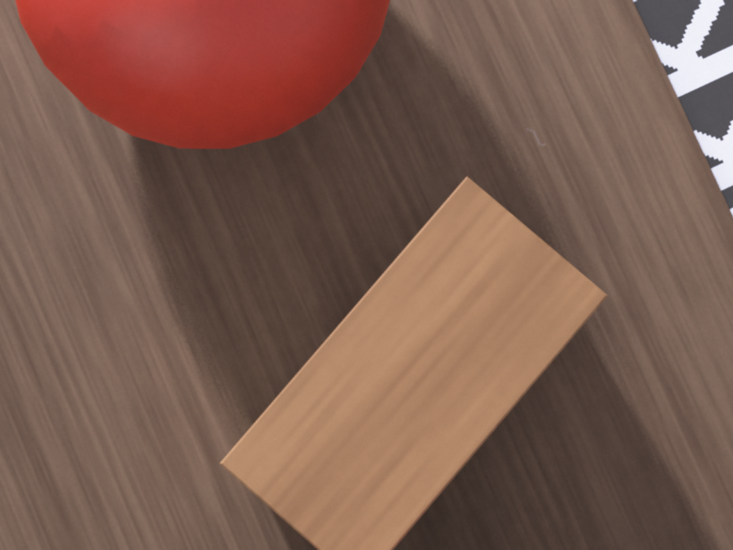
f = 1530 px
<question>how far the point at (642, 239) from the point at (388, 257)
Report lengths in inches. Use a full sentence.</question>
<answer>In the real scene, the point at (642, 239) and the point at (388, 257) are separated by 1.9 inches, point to point.</answer>
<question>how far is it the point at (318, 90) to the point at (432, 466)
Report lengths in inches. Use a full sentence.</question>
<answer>Measured point to point, the point at (318, 90) and the point at (432, 466) are 2.6 inches apart.</answer>
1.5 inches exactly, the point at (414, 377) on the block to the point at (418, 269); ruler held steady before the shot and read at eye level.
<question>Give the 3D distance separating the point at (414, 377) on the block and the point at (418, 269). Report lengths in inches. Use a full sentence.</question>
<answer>Measured point to point, the point at (414, 377) on the block and the point at (418, 269) are 1.5 inches apart.</answer>
